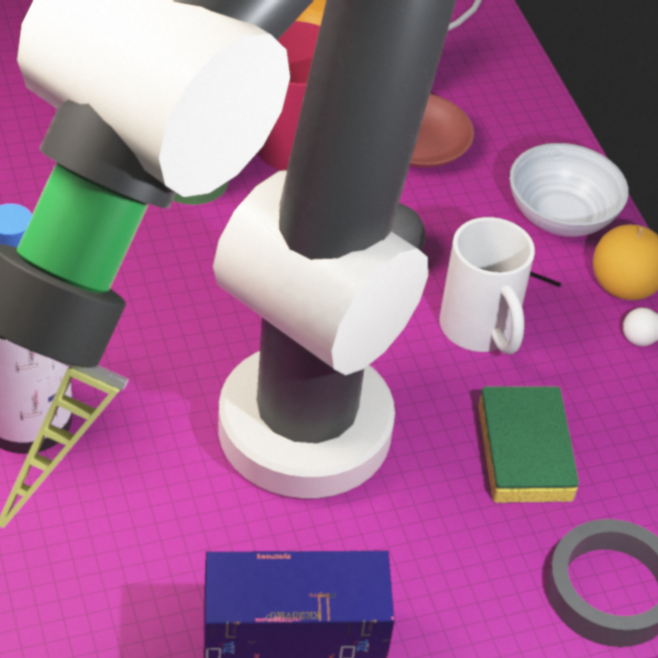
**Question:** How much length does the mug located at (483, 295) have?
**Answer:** around 11.2 centimetres

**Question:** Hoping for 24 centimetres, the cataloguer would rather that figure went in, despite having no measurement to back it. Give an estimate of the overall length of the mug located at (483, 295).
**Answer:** I make the mug located at (483, 295) about 11.2 centimetres.

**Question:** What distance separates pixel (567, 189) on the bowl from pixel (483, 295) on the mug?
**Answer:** They're about 23.4 centimetres apart.

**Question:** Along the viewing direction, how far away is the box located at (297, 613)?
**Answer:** Roughly 116.5 centimetres from the viewpoint.

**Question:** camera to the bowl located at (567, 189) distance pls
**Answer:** The depth is 159.1 centimetres.

